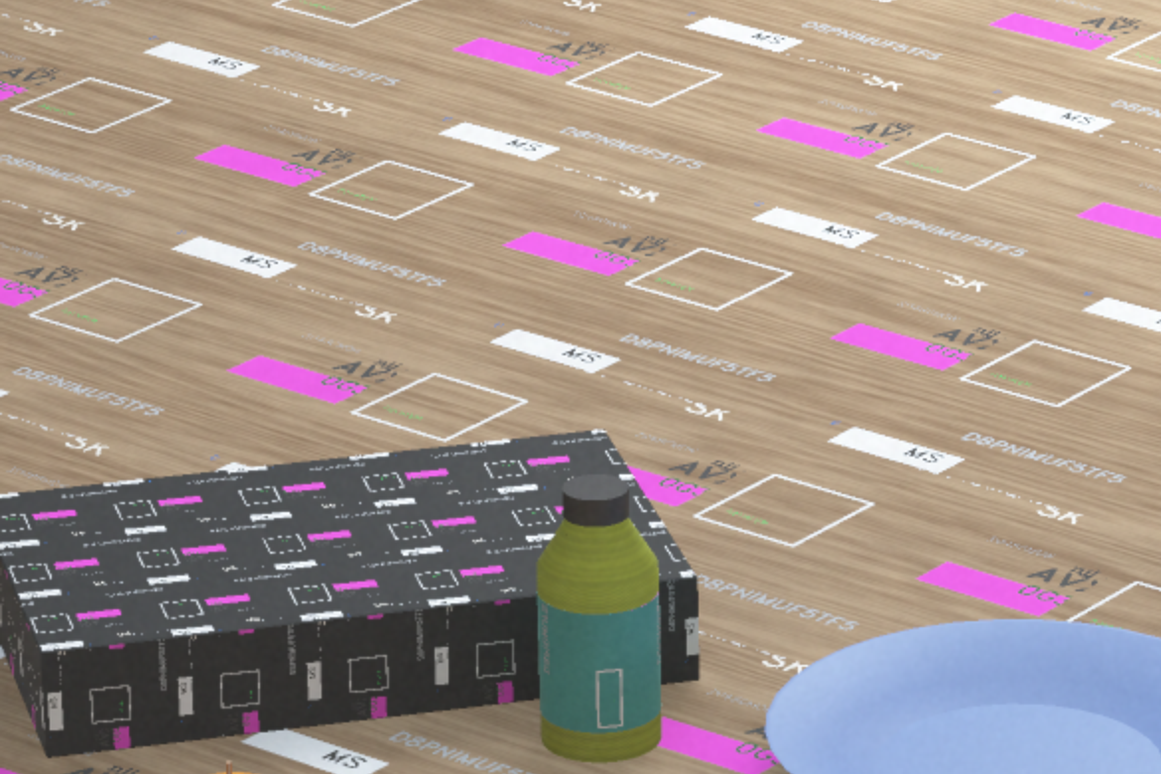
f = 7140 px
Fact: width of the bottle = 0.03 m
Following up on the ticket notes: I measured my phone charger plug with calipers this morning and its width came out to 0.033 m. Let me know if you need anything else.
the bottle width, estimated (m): 0.03
